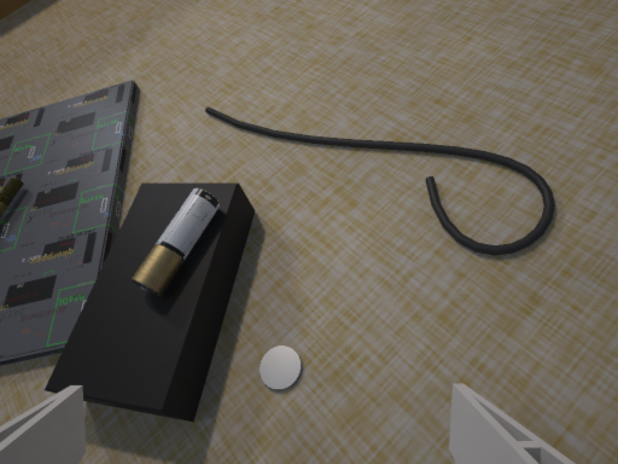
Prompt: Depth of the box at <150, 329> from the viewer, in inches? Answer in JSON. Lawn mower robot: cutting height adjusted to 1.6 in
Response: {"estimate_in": 6.9}

